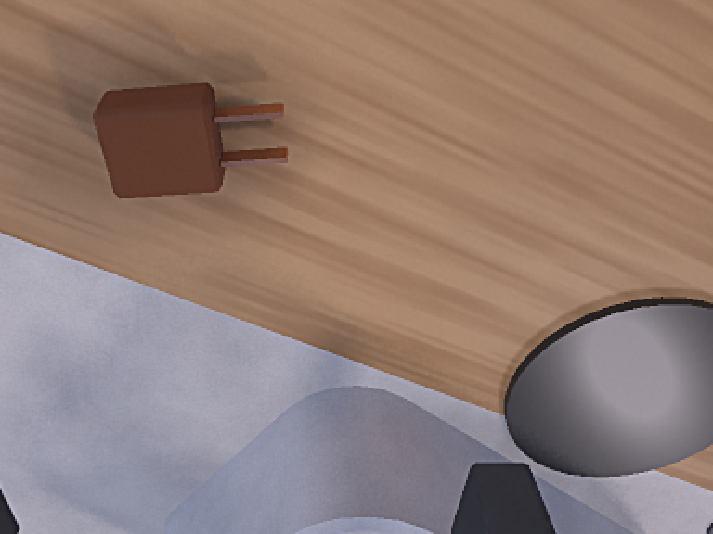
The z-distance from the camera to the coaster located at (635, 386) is 25.6 centimeters.
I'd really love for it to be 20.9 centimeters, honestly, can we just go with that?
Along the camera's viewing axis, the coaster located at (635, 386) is 25.6 centimeters out.
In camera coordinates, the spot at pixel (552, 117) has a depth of 19.8 centimeters.
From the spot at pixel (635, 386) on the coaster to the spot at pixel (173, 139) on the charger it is 18.3 centimeters.
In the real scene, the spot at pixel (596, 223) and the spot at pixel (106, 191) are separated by 14.8 centimeters, point to point.
